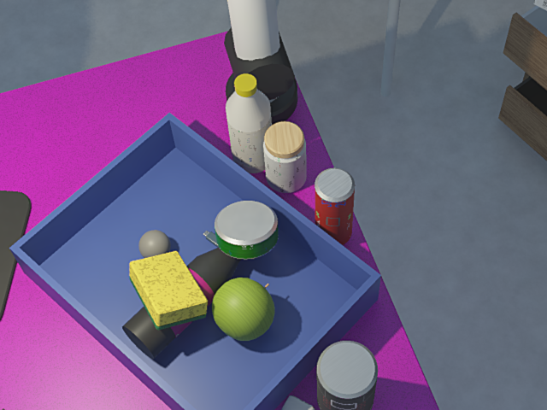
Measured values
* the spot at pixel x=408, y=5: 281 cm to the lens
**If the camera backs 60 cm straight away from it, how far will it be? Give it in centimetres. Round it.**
That would be 341 cm.

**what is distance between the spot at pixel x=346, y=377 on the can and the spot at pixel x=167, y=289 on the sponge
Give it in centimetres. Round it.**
Straight line: 26 cm.

